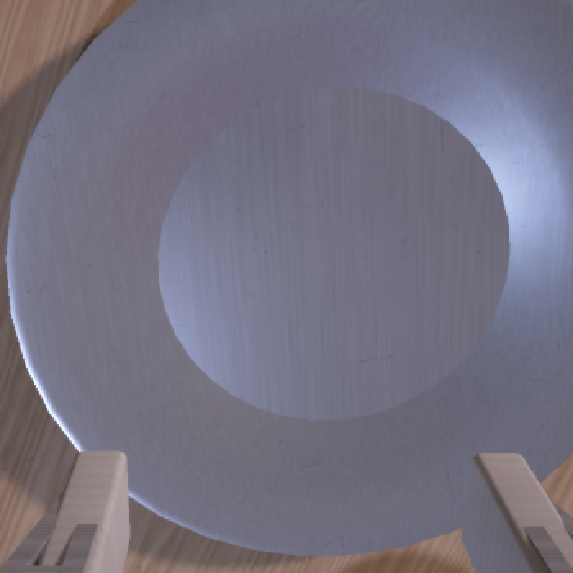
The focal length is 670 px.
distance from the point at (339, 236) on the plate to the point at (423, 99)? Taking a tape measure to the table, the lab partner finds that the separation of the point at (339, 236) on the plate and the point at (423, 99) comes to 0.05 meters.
0.05 meters

